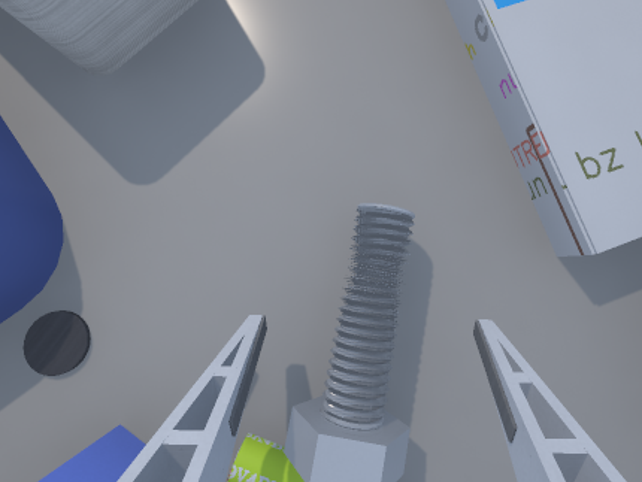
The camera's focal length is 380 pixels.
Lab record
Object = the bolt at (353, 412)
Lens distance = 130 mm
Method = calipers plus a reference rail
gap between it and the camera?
130 mm.
